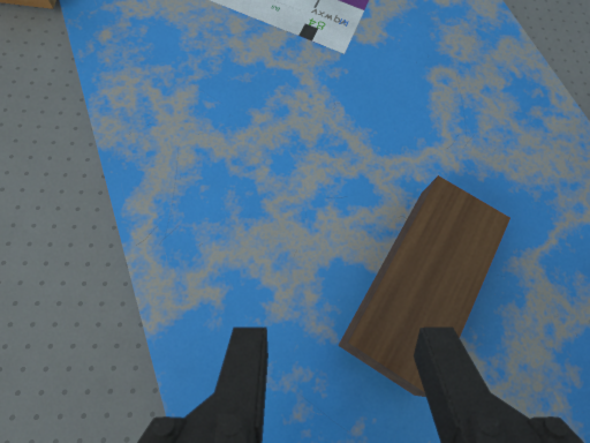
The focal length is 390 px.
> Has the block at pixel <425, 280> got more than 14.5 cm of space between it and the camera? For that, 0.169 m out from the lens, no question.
Yep.
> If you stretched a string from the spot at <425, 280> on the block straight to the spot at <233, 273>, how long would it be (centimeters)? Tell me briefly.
I get 8.5 cm.
